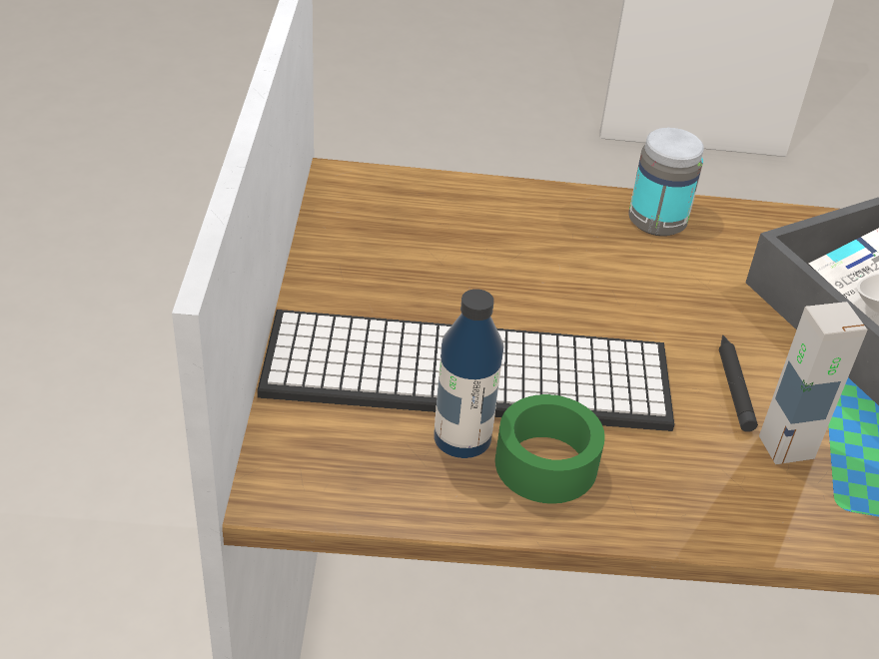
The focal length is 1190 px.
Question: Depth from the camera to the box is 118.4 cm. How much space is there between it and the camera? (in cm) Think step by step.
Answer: Distance from the camera ~ 118.4 cm (your figure)
No estimate is needed, so the answer is 118.4 cm.
